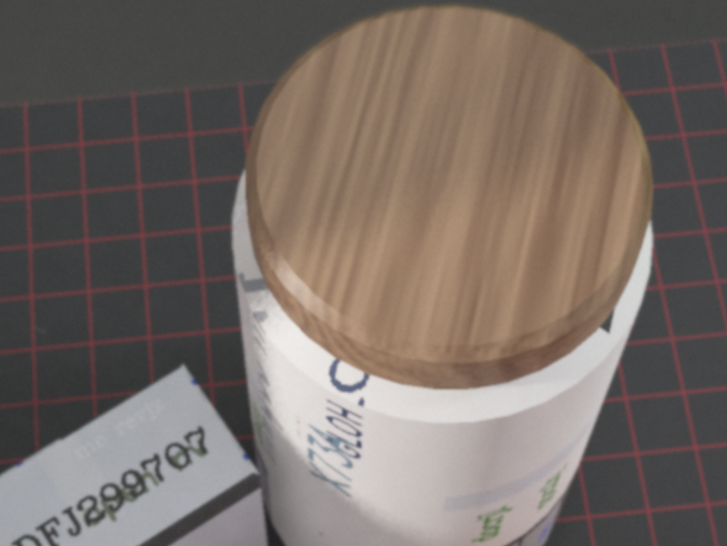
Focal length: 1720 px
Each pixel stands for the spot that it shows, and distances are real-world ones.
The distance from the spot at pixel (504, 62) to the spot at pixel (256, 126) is 4 cm.
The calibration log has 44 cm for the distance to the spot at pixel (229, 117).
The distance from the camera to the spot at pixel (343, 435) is 29 cm.
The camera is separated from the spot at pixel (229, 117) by 44 cm.
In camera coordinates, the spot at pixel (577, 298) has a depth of 26 cm.
